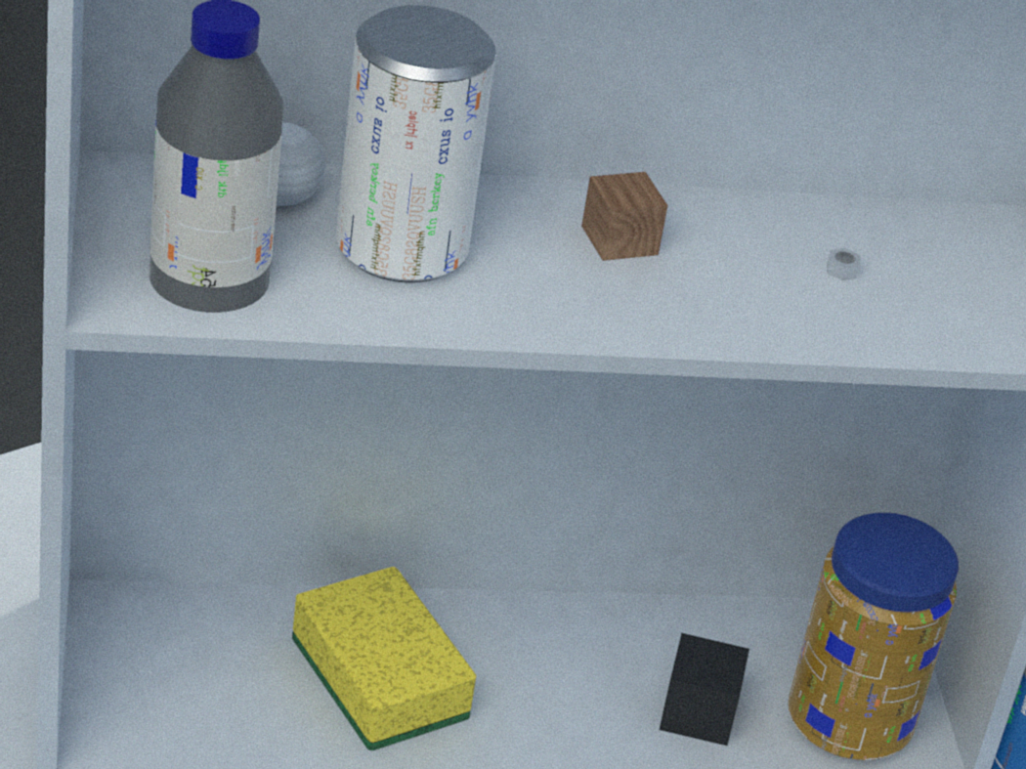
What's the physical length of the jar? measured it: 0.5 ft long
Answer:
0.5 ft
